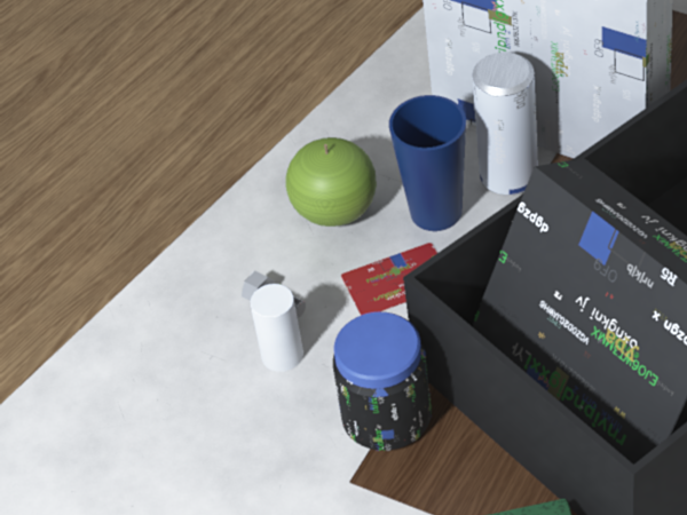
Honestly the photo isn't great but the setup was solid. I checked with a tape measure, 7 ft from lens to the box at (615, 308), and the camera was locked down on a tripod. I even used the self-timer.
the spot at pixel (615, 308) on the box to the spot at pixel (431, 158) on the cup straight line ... 1 ft
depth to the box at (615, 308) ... 7 ft
